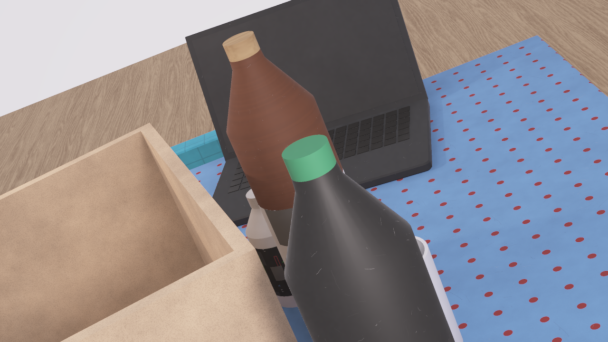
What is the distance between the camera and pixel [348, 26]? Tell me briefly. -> Maybe 56.3 inches.
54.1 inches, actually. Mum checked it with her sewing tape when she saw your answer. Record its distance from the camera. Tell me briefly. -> That's given as 54.1 inches.
